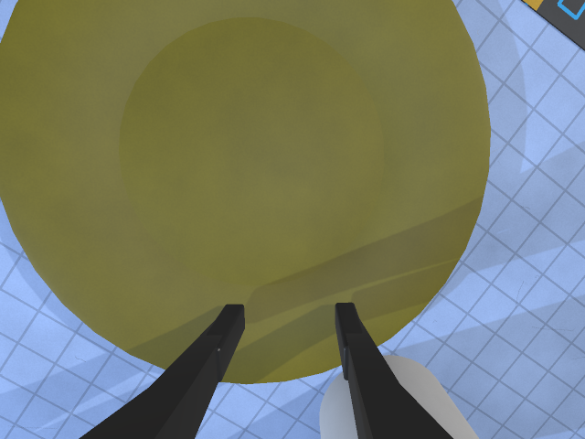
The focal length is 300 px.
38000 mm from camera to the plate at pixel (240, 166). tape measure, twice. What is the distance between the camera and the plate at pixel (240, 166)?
I think there's been a mix-up: it looks like 151 mm, not 38000 mm.
